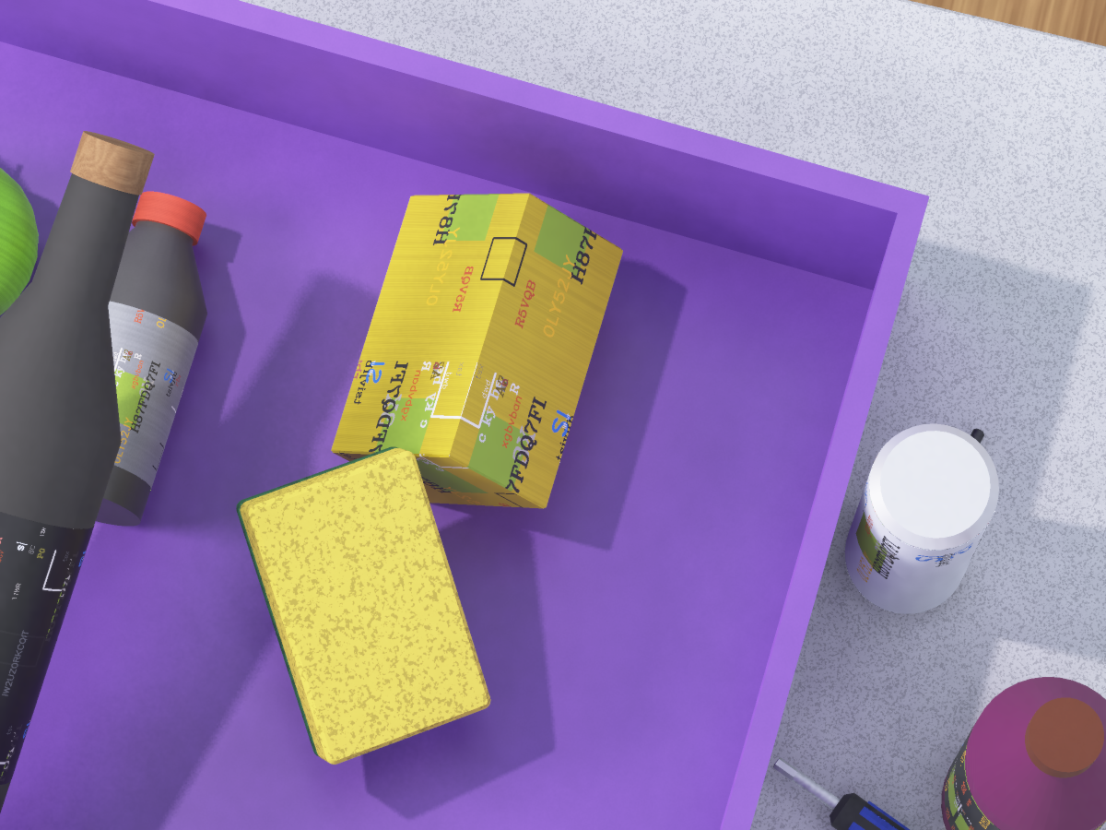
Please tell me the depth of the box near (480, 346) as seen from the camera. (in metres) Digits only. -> 1.94
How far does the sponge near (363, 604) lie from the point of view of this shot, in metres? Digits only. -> 1.93
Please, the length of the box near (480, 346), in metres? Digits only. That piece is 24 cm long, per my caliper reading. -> 0.24
